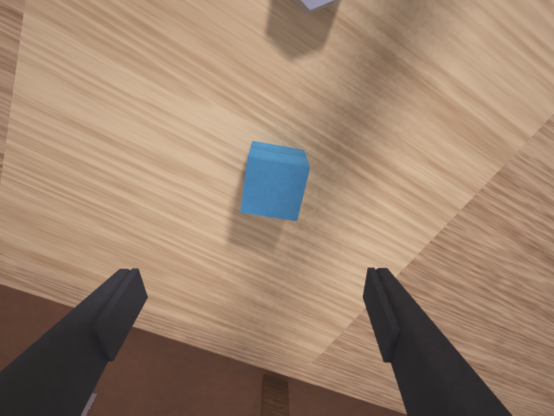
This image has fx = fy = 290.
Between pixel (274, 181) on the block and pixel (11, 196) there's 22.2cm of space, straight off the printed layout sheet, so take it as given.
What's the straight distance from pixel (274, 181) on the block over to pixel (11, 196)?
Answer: 22.2cm, as you mentioned.
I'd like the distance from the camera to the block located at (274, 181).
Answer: That's 18.7cm.
